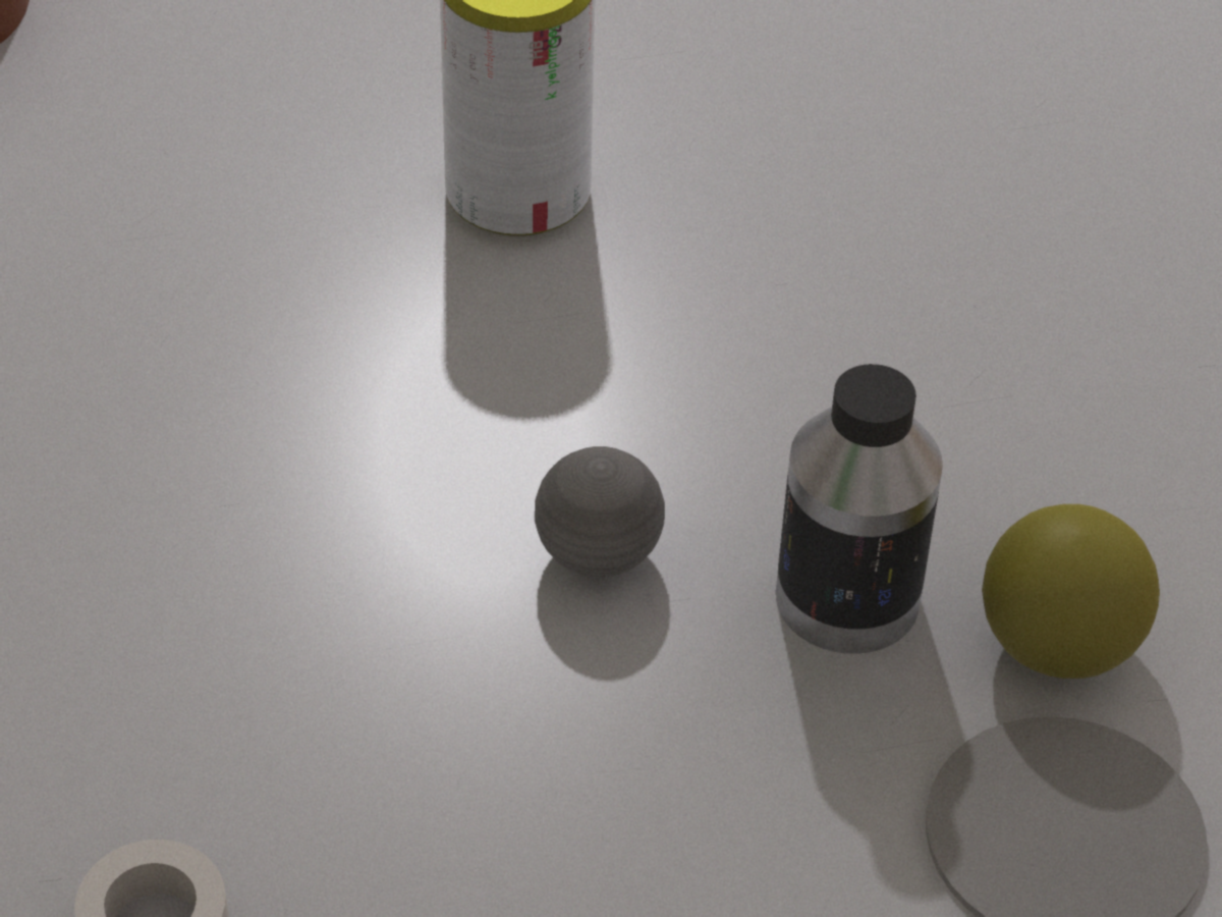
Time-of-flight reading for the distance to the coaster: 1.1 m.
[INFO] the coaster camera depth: 1.1 m
